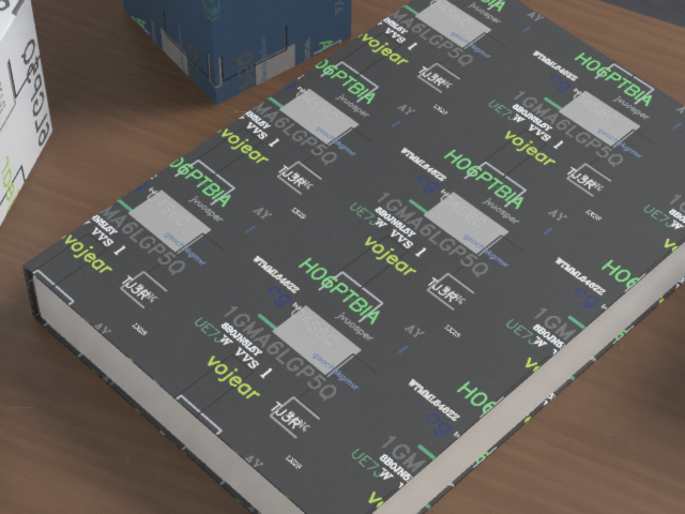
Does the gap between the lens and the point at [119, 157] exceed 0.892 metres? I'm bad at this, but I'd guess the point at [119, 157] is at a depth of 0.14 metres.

No.

